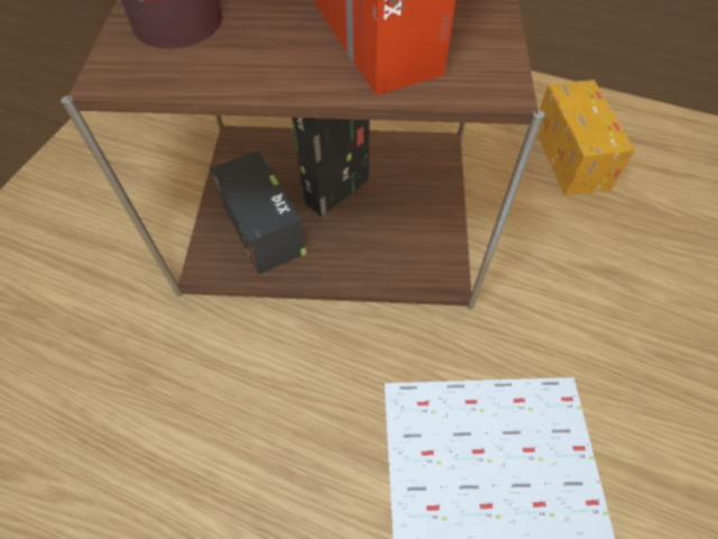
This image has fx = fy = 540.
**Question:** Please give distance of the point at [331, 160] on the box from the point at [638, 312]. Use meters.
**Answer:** Approximately 0.408 meters

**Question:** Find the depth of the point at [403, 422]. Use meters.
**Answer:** Approximately 0.571 meters

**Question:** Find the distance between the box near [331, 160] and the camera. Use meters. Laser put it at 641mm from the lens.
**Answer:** 0.641 meters

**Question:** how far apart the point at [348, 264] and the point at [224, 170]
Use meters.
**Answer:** Approximately 0.189 meters

